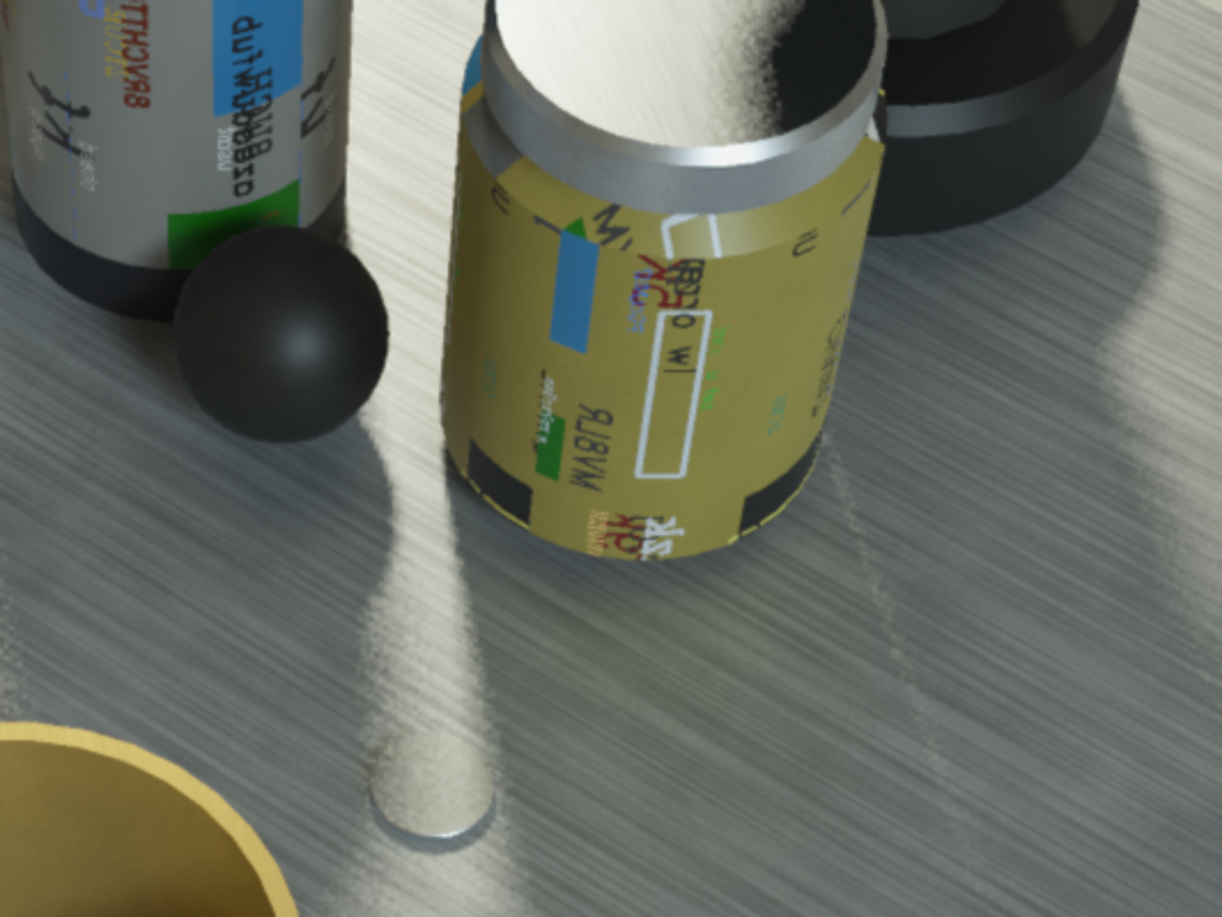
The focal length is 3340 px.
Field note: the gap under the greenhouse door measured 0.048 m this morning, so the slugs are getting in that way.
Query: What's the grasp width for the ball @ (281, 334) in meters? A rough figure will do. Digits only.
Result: 0.04
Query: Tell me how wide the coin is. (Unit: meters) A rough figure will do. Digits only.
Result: 0.02
